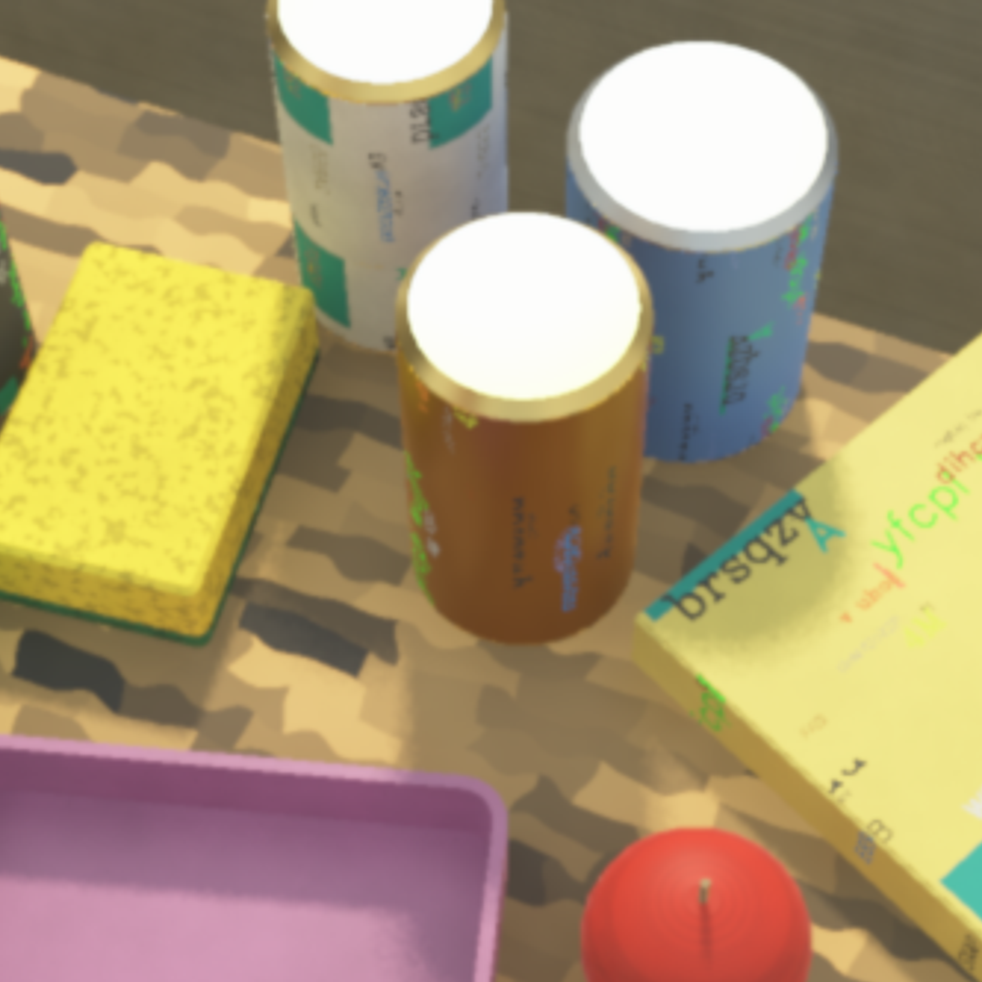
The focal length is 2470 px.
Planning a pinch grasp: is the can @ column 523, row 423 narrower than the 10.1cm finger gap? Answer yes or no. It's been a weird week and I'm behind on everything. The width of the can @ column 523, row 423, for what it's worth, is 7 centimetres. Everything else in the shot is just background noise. yes
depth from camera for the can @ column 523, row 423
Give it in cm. around 67.9cm
